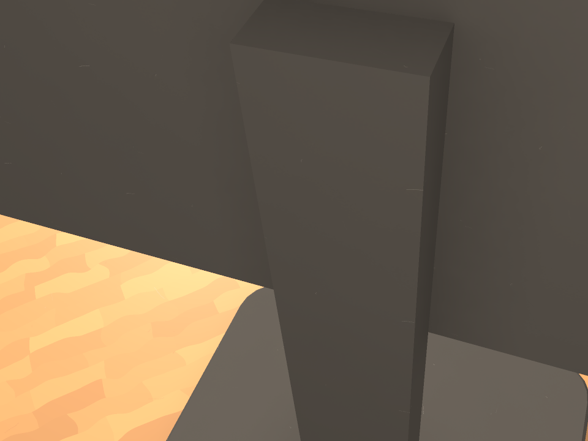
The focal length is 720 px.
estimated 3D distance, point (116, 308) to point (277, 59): 33.7 centimetres
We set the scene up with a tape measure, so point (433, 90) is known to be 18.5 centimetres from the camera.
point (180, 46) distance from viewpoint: 23.8 centimetres
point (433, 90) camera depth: 18.5 centimetres
